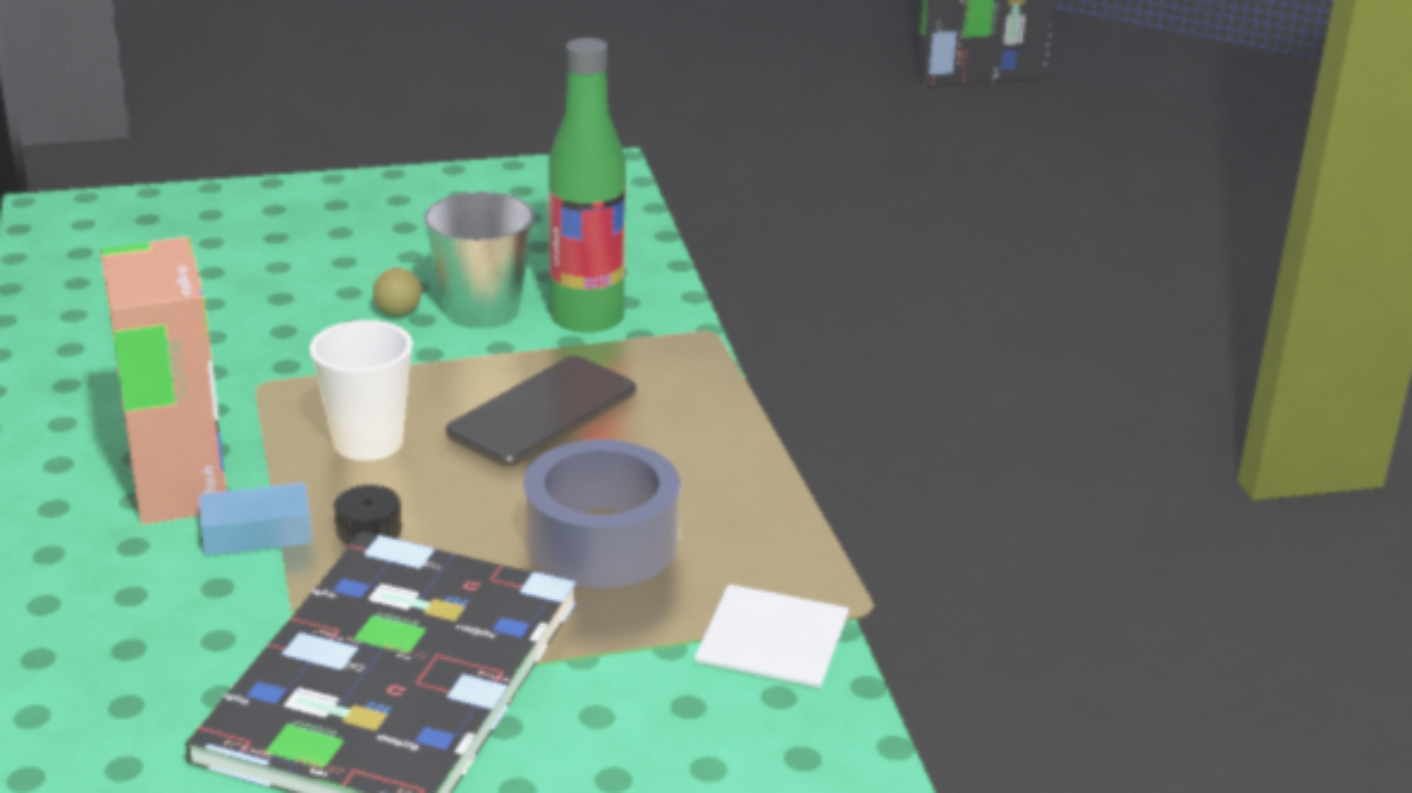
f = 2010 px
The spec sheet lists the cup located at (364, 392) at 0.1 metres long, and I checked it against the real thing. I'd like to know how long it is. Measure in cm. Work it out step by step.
Actual span ≈ 10.0 cm (from the question)
So the length is 10.0 cm.
